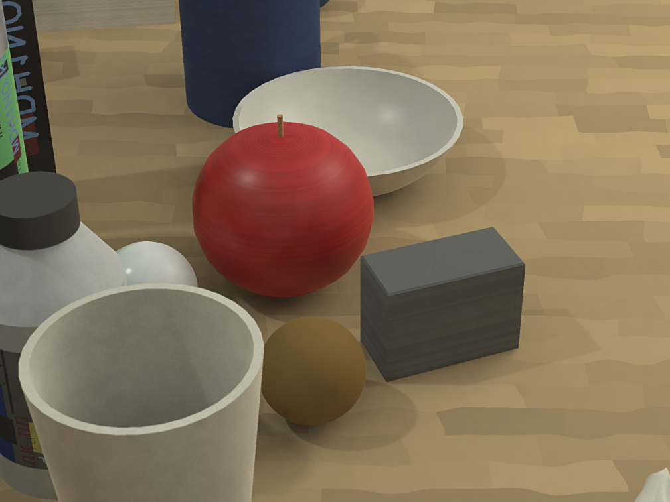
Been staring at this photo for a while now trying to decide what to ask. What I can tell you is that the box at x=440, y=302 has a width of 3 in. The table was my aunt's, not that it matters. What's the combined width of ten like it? 30 in
